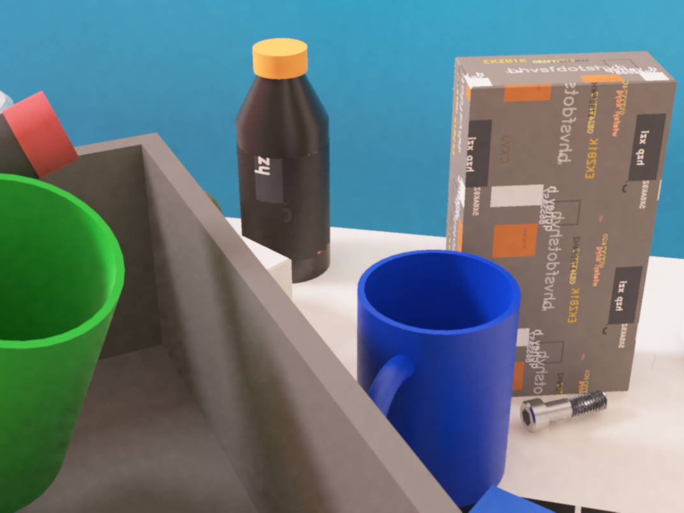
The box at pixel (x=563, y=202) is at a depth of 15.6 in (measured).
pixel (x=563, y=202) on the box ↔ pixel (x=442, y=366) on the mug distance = 3.4 in
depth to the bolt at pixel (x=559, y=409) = 16.5 in
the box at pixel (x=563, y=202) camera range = 15.6 in
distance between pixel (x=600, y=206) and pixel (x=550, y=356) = 2.7 in
